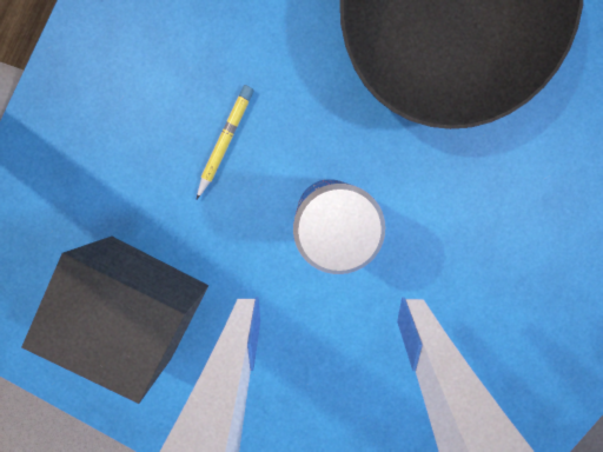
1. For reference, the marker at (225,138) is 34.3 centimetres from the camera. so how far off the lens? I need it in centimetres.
34.3 centimetres
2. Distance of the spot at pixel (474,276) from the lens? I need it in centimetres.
37.3 centimetres
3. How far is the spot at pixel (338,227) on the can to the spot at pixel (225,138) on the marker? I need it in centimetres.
16.7 centimetres
